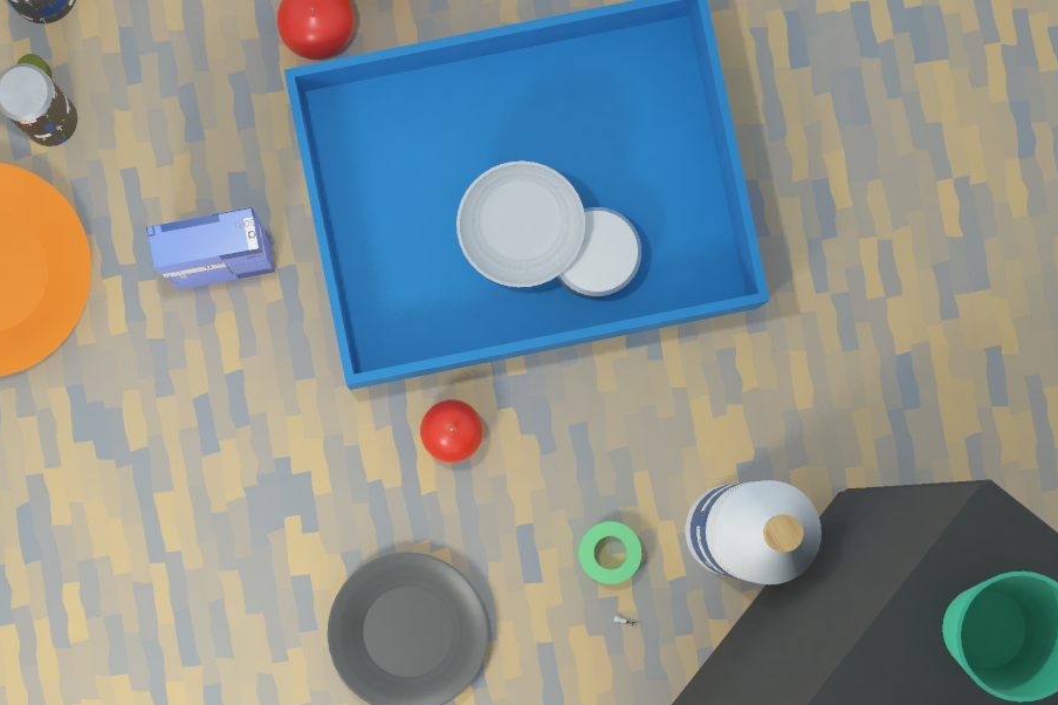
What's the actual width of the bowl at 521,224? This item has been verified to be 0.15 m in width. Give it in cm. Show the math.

True size = 15.0 cm, as given
So the width is 15.0 cm.
